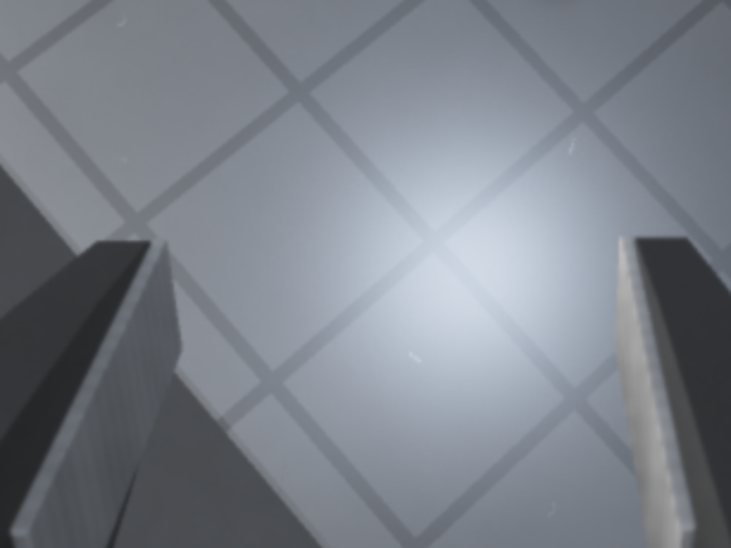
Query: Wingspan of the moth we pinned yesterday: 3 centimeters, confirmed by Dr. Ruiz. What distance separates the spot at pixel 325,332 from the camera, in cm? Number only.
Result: 34
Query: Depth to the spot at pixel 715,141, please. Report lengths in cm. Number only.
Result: 35
